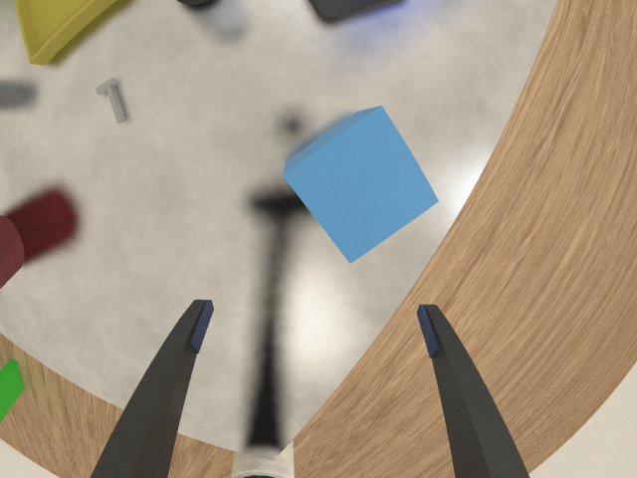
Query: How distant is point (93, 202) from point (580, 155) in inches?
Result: 68.5 in
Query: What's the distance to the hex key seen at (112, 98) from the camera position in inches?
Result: 6.7 in
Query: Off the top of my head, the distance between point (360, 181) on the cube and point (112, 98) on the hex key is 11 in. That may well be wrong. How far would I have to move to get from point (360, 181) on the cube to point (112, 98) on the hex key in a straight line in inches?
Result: 7.3 in
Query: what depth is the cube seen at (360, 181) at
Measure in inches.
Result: 6.1 in
